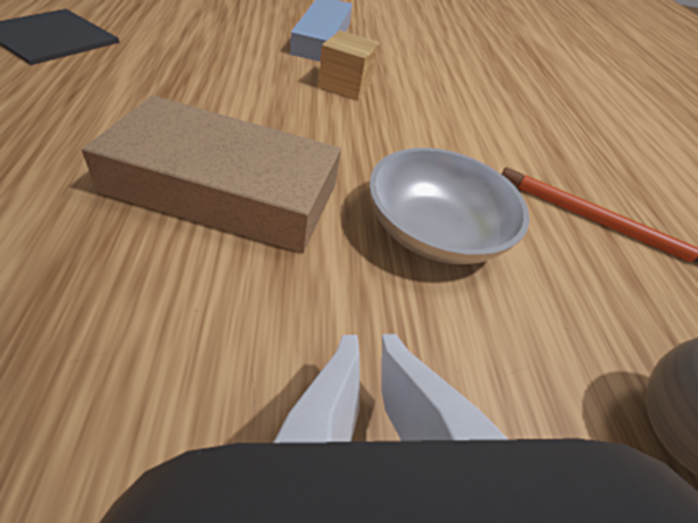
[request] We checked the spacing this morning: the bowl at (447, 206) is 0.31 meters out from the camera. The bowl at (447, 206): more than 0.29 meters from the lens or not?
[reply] Yes.
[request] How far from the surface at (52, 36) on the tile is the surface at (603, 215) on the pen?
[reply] I get 0.5 meters.
